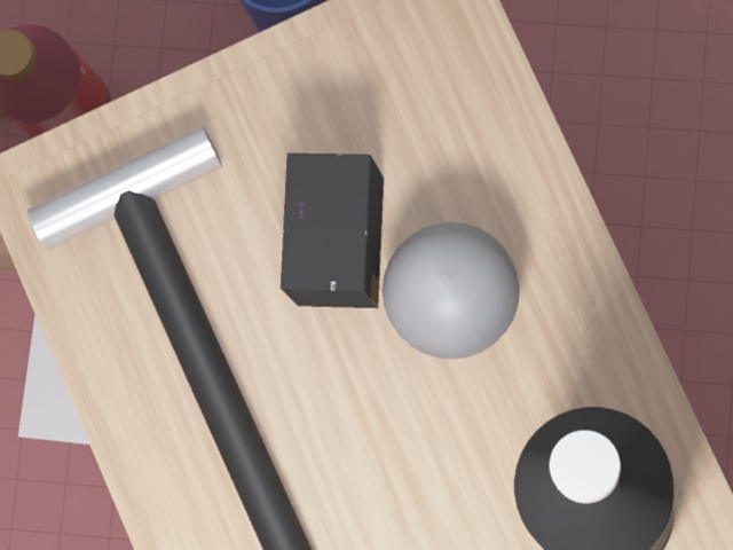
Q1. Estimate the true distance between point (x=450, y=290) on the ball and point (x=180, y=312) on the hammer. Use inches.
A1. approximately 6.4 inches

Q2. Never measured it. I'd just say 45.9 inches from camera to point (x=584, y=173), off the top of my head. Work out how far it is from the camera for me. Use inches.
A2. approximately 69.5 inches

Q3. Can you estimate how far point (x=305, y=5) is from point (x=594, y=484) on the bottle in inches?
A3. approximately 26.5 inches

